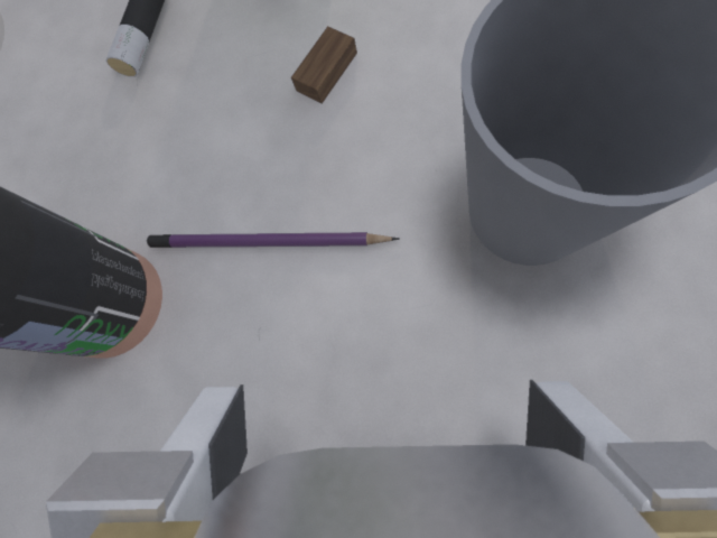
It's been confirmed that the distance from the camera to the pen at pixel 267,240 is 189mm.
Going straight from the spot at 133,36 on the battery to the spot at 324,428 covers 196mm.
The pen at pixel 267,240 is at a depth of 189mm.
